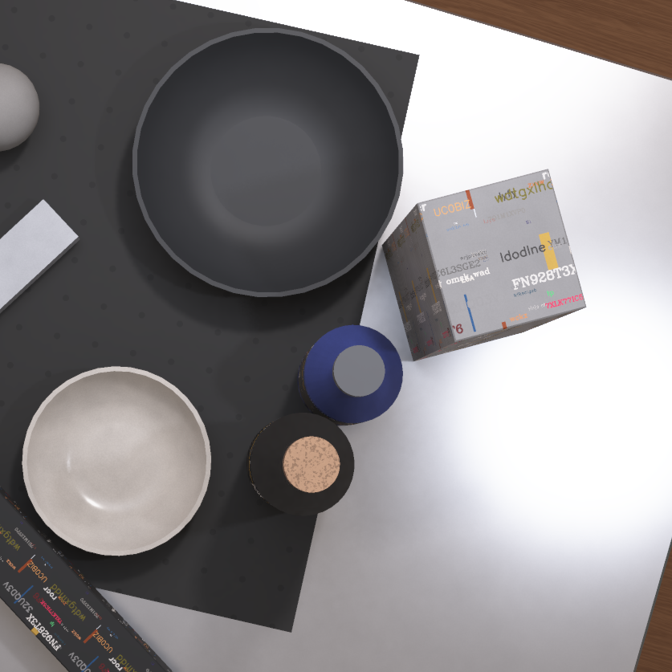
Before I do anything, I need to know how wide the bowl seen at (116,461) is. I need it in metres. 0.12 meters
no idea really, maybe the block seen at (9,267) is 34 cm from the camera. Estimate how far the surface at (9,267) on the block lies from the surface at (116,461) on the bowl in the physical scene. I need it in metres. 0.14 meters
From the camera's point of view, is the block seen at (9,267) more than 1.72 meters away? no
